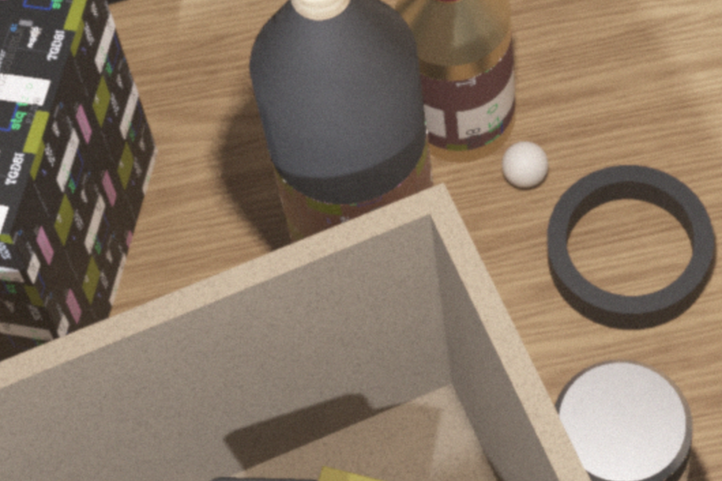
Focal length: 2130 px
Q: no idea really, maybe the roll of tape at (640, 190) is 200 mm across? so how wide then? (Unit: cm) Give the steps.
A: Distance from the camera ≈ 126.6 cm
Opposite edges: (548, 241), (711, 253)
Span in the image = √((711 - 548)² + (253 - 241)²) = 163 px
Real span = distance from the camera × span in the image / focal length = 126.6 × 163 / 2130 = 9.7 cm
